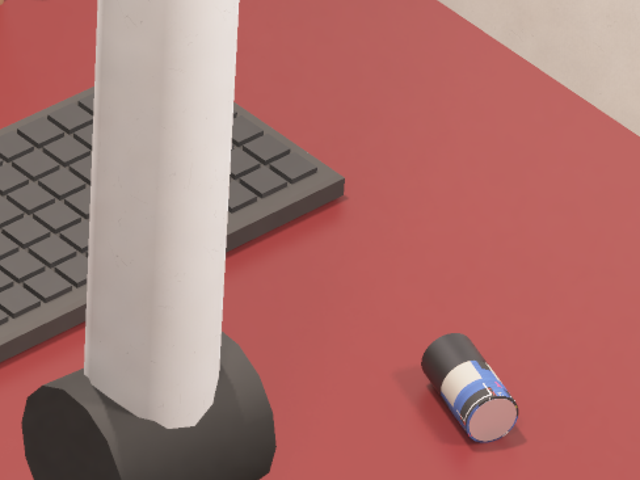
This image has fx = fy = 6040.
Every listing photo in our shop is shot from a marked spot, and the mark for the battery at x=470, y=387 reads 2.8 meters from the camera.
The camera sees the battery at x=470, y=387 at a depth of 2.8 meters.
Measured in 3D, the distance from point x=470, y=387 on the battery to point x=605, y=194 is 0.21 meters.
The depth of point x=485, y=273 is 2.91 meters.
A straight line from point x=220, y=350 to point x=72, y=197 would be 0.34 meters long.
